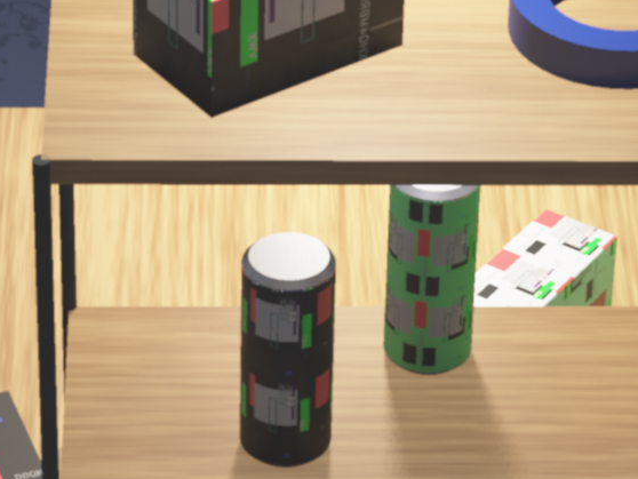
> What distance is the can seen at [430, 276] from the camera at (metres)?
2.09 m
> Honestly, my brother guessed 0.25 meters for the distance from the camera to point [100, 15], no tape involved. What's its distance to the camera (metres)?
1.91 m
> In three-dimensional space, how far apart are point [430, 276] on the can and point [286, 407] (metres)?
0.12 m
